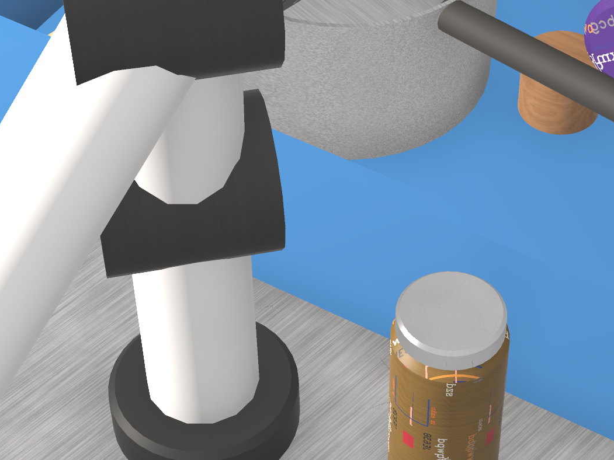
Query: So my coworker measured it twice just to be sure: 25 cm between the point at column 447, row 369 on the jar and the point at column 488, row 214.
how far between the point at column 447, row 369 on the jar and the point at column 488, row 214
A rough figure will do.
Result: 25 cm
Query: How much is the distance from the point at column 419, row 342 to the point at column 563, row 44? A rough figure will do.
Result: 35 cm
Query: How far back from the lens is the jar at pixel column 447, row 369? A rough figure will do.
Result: 87 cm
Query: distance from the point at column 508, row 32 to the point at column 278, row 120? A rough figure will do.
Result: 17 cm
